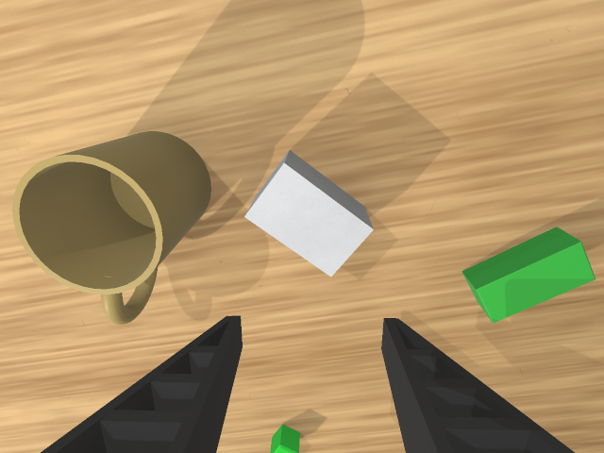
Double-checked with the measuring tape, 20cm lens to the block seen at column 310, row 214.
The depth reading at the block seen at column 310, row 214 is 20cm.
